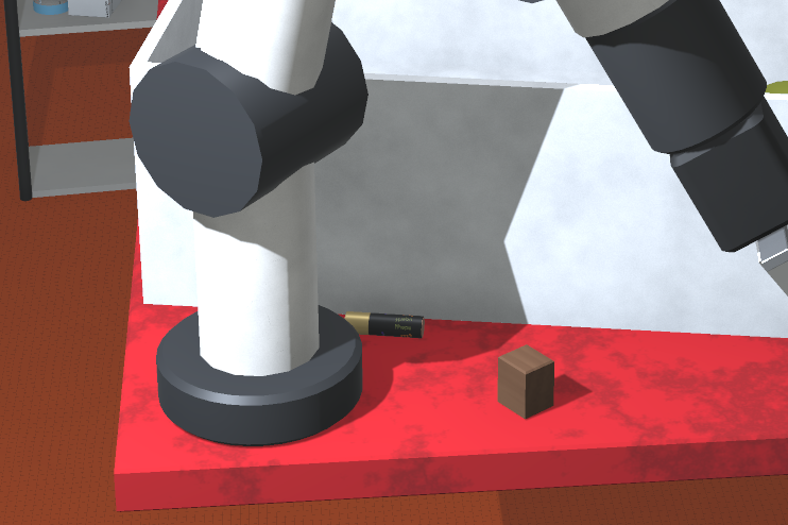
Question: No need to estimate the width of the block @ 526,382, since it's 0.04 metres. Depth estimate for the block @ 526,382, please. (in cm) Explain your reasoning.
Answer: Real span ≈ 4.0 cm, as given
Edges: (498, 382), (553, 382)
Apparent span = 553 - 498 = 55 px
Focal length ≈ 2430 px
Depth = focal length * real span / apparent span = 2430 * 4.0 / 55 = 176.7 cm
